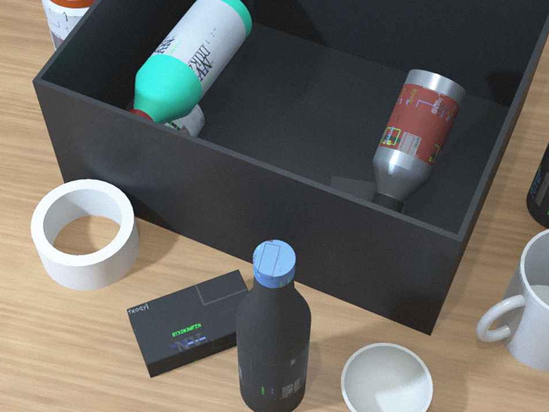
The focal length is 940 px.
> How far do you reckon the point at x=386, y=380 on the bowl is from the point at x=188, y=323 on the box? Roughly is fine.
19 centimeters.
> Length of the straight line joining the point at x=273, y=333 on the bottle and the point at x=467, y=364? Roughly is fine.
24 centimeters.
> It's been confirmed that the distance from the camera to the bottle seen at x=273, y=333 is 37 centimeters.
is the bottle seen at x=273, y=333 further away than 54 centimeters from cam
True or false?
False.
